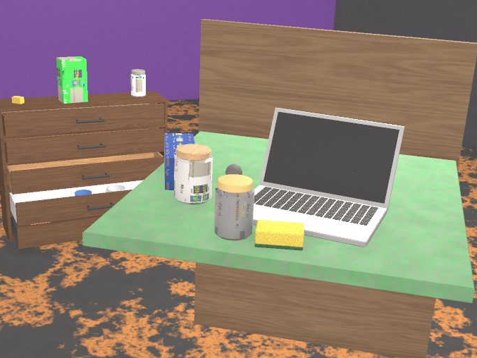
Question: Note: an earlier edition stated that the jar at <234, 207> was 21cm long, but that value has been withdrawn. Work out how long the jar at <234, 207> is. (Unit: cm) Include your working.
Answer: Distance ≈ 133.8 cm
Edge pixels: (233, 240), (235, 174)
Span in the image = √((235 − 233)² + (240 − 174)²) = 66 px
Focal length ≈ 700 px
Real span = distance × span in the image ÷ focal length = 133.8 × 66 ÷ 700 = 12.6 cm
